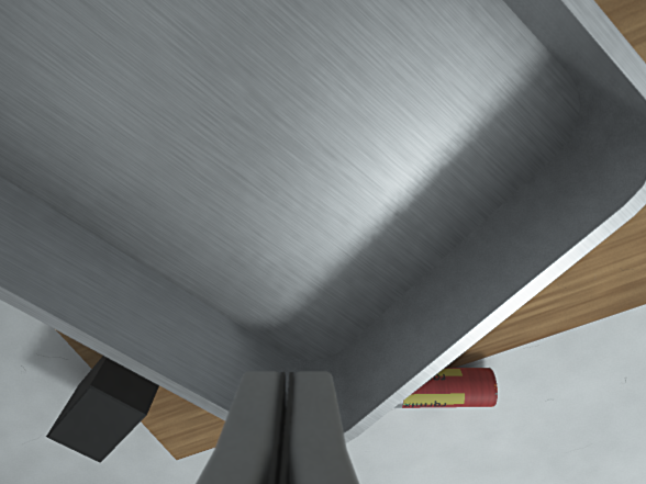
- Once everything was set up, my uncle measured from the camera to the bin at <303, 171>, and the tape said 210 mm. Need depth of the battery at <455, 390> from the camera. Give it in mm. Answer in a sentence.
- That's 248 mm.
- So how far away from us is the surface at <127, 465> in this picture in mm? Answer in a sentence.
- The camera is 310 mm from the surface at <127, 465>.
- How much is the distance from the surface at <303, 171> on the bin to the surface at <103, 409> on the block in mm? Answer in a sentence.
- I get 149 mm.
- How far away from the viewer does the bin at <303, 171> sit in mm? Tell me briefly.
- Depth: 210 mm.
